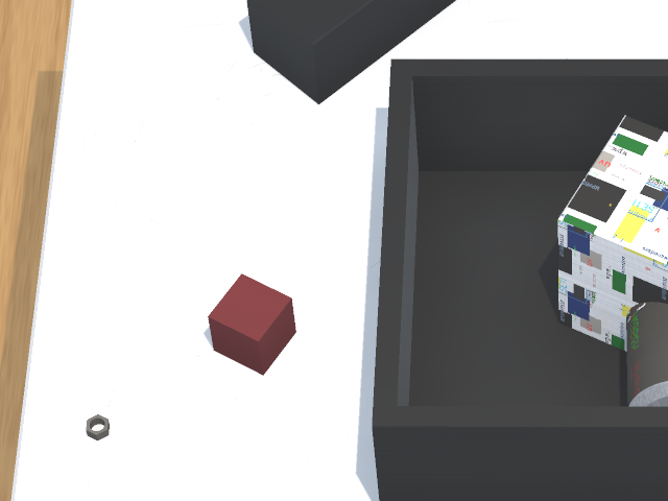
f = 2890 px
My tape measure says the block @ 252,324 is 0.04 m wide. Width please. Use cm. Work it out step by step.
Physical span ~ 4.0 cm, as given
There's nothing to calculate: the width is 4.0 cm.
